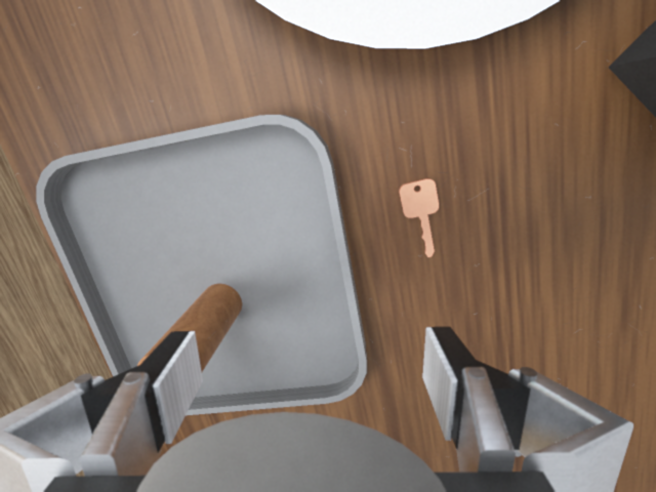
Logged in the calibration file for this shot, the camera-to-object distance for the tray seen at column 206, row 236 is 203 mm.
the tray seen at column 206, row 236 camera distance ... 203 mm
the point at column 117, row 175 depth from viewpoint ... 196 mm
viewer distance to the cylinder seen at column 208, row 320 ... 178 mm
